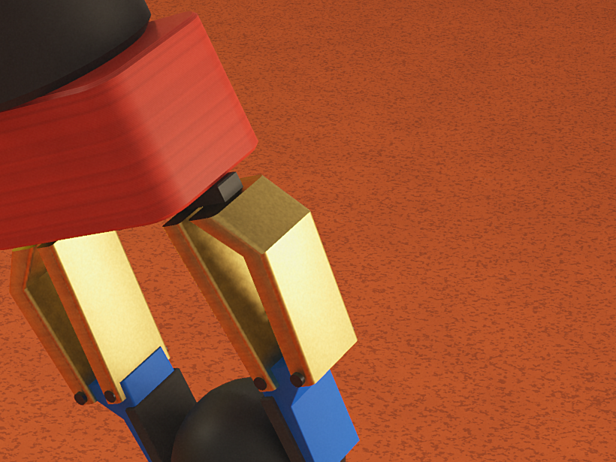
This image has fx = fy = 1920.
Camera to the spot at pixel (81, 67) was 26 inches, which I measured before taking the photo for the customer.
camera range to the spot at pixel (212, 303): 27.1 inches
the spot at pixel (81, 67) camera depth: 26 inches
